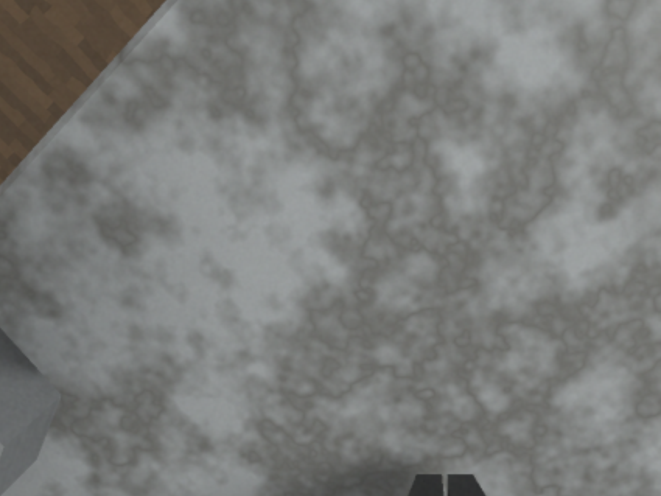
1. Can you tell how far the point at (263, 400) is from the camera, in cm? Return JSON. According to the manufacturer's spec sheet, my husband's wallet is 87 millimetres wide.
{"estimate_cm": 12}
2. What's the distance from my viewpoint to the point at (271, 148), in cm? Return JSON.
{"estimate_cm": 10.3}
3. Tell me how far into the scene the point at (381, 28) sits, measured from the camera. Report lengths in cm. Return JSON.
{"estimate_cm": 9.3}
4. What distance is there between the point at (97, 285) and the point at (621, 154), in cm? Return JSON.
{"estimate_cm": 10}
